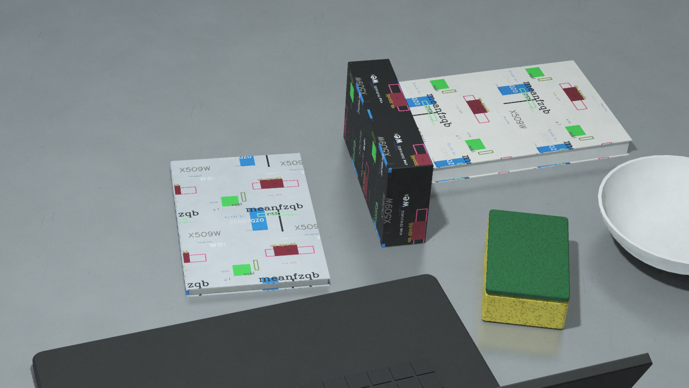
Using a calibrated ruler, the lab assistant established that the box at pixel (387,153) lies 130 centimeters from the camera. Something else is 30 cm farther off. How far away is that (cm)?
160

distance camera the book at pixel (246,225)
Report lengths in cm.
134

